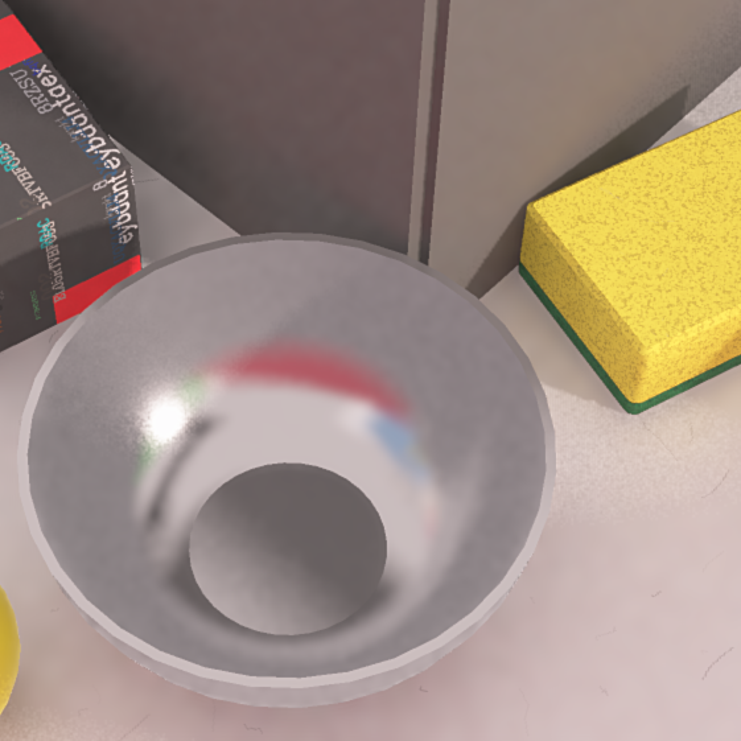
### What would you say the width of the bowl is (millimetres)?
156 mm

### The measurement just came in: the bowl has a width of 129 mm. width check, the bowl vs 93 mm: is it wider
yes

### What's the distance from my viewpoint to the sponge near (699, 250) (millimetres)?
567 mm

